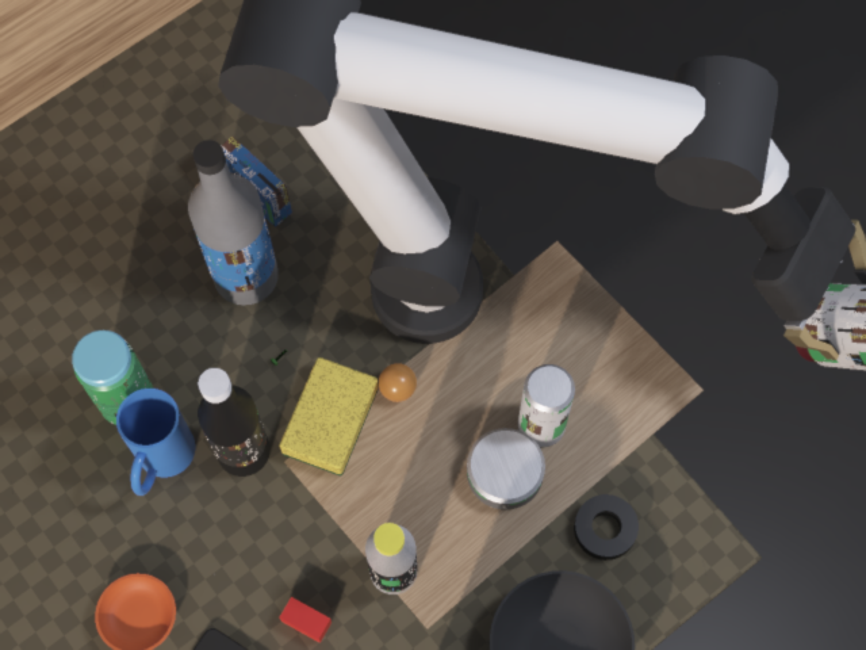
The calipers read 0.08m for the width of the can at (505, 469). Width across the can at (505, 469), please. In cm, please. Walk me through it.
Real size = 8.0 cm (given)
Answer: 8.0 cm
